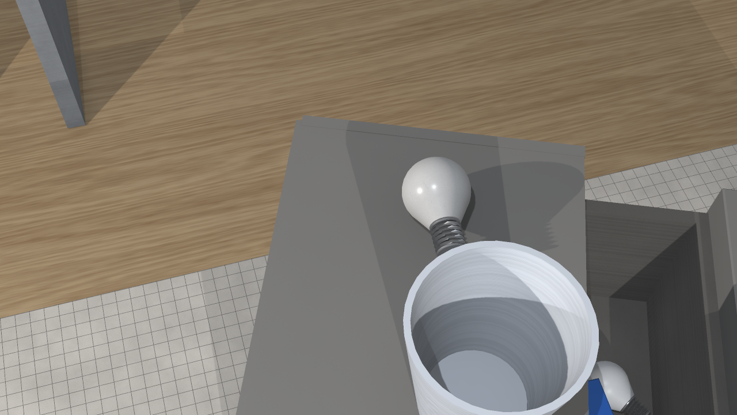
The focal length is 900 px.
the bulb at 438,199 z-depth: 47 centimetres
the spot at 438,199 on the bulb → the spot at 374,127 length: 8.4 centimetres
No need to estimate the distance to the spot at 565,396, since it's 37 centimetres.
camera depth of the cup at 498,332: 45.7 centimetres
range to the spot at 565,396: 37 centimetres
